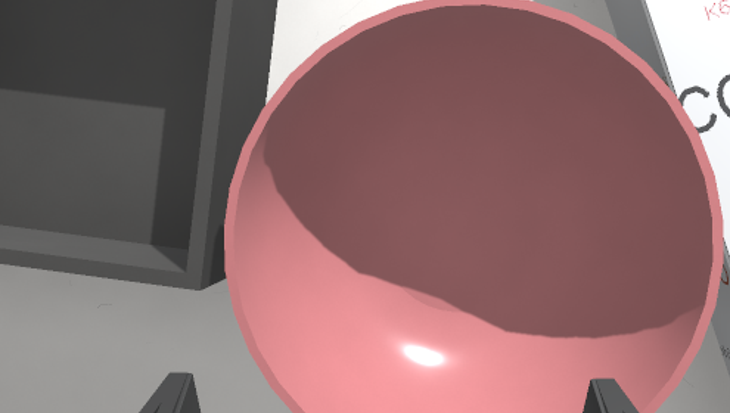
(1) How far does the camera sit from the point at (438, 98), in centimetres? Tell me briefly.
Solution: 24.6 centimetres.
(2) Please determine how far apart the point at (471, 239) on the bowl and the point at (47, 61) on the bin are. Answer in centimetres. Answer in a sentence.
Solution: I'd say 17.8 centimetres.
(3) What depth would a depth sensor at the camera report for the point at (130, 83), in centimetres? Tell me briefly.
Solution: 26.7 centimetres, roughly.
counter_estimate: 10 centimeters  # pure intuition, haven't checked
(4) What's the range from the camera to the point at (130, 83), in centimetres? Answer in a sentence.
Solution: It's 26.7 centimetres away.
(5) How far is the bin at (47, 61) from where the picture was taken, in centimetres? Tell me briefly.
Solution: 26.9 centimetres, roughly.
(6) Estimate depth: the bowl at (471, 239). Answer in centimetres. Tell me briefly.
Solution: Somewhere near 25.7 centimetres.
